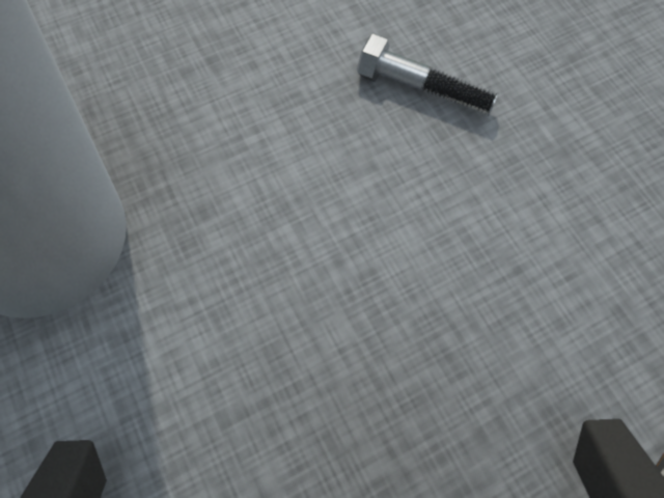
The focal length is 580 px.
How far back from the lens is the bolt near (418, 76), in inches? Approx. 7 in
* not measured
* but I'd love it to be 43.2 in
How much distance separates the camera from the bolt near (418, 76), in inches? Approx. 7 in
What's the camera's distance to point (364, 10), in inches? Approx. 7.9 in
